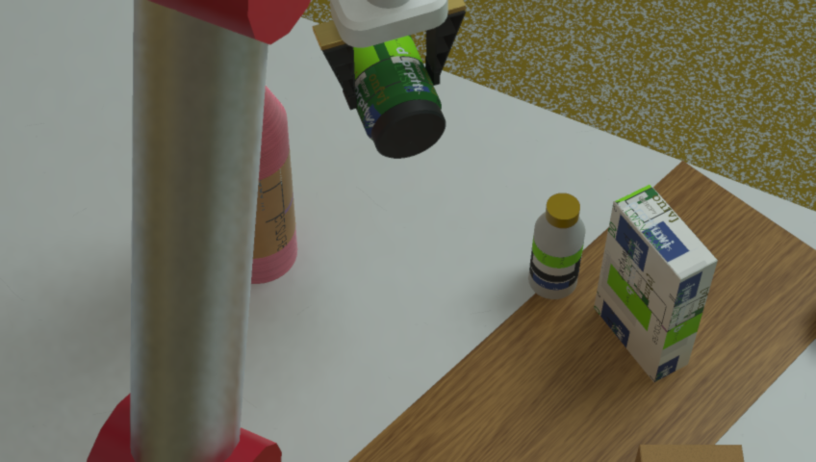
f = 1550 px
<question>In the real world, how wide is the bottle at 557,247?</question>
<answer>about 5 cm</answer>
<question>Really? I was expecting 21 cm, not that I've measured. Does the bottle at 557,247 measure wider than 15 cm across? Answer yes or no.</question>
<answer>no</answer>
